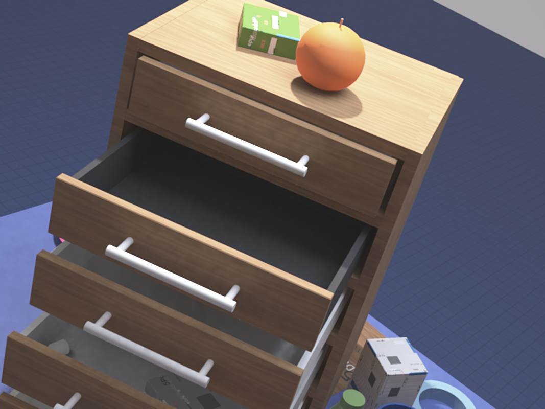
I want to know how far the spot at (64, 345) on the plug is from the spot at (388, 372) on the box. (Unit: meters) 0.426
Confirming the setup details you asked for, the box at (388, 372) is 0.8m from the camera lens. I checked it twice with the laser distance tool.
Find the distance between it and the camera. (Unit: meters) 0.8
